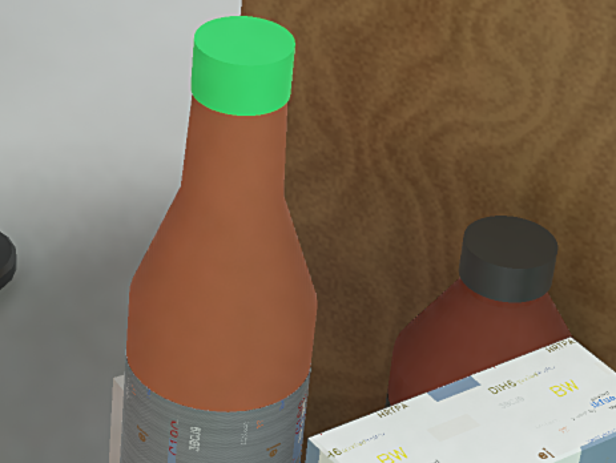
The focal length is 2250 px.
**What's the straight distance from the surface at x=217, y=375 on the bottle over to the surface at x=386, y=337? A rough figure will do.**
13 centimeters

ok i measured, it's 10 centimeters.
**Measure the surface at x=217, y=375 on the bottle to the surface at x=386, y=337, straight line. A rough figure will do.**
10 centimeters

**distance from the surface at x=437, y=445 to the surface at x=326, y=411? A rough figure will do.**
20 centimeters

